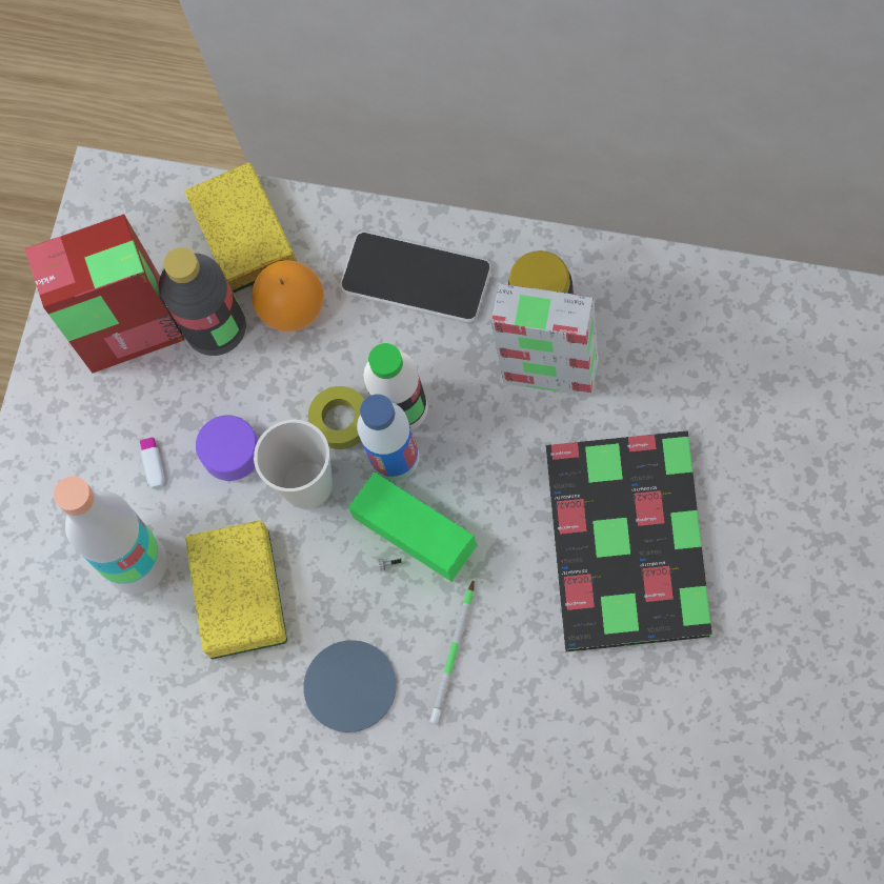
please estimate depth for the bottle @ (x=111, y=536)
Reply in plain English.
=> The camera sees the bottle @ (x=111, y=536) at a depth of 1.84 m.
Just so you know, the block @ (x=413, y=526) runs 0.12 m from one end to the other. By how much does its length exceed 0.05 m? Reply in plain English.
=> That comes to 0.07 m.
